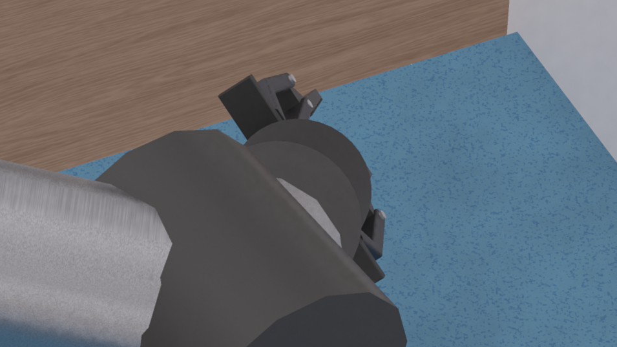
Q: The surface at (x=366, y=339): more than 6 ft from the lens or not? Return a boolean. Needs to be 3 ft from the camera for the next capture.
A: false
